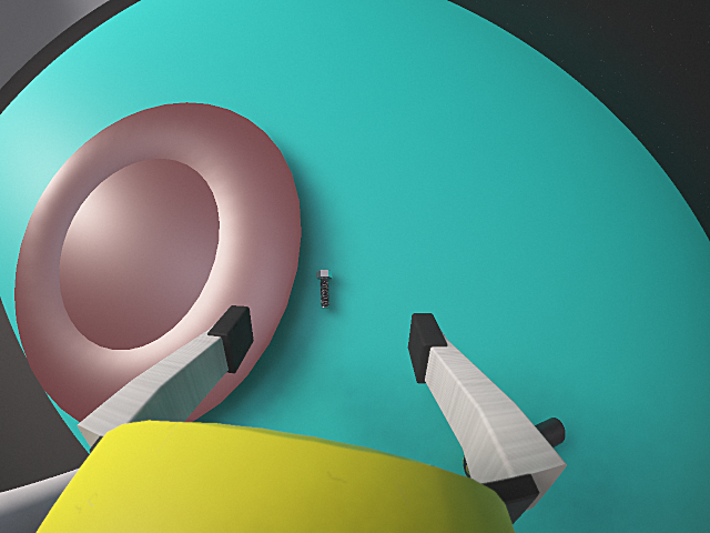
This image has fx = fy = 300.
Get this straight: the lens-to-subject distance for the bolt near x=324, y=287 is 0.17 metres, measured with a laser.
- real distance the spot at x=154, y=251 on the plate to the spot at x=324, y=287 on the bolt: 0.114 metres
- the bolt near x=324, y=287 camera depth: 0.17 metres
